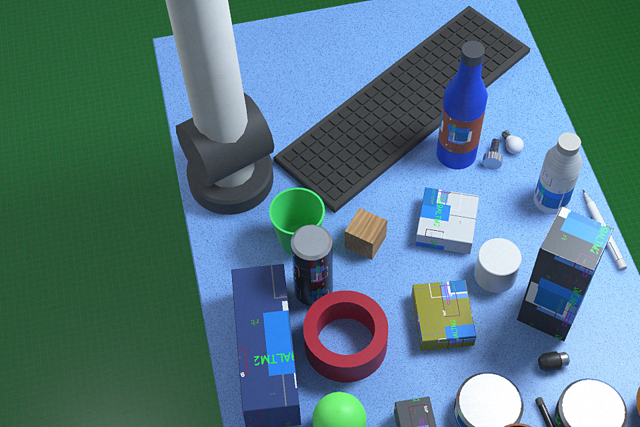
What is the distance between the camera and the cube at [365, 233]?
about 4.7 feet
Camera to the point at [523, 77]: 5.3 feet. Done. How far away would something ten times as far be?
53 feet
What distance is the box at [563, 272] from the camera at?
about 4.1 feet
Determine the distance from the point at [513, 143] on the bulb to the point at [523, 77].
about 0.5 feet
